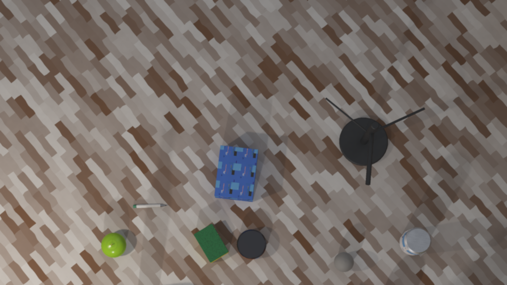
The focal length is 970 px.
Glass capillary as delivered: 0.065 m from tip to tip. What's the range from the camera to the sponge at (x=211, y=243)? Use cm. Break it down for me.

Actual size: about 6.0 cm
Opposite edges: (202, 248), (220, 238)
Size in the image = sqrt((220 - 202)^2 + (248 - 238)^2) = 21 px
Depth = focal length * actual size / size in the image = 970 * 6.0 / 21 = 277.1 cm
